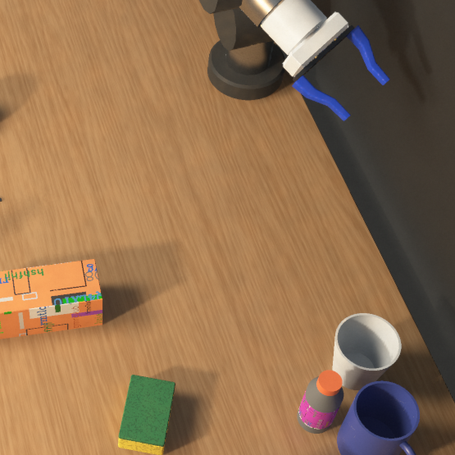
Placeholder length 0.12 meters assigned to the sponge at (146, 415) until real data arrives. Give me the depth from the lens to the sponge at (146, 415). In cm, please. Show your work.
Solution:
Physical size ≈ 9.9 cm
Edge pixels: (139, 451), (153, 378)
Size in pixels = √((153 − 139)² + (451 − 378)²) = 74 px
Focal length ≈ 1000 px
Depth = focal length × physical size ÷ size in pixels = 1000 × 9.9 ÷ 74 = 133.8 cm
